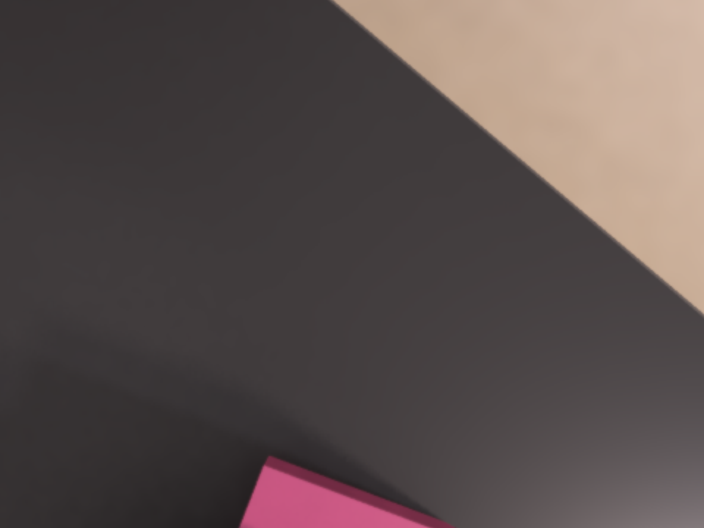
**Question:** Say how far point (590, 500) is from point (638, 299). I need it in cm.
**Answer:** 5.5 centimeters

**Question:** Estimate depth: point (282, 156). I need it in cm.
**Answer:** 18.8 centimeters

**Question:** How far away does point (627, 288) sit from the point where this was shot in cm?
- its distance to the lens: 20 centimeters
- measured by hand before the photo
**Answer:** 20 centimeters

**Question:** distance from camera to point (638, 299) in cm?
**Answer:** 20 centimeters

